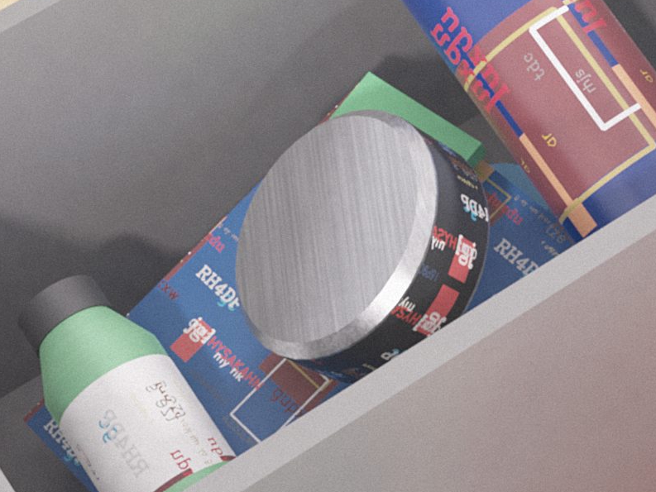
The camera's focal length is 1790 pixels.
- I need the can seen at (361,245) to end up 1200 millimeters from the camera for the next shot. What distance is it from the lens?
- Estimated at 551 millimeters.
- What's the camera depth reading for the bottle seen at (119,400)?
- Approximately 567 millimeters.
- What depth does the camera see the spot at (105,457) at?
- Roughly 565 millimeters.
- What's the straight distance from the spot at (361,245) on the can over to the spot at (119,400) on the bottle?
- Around 92 millimeters, point to point.
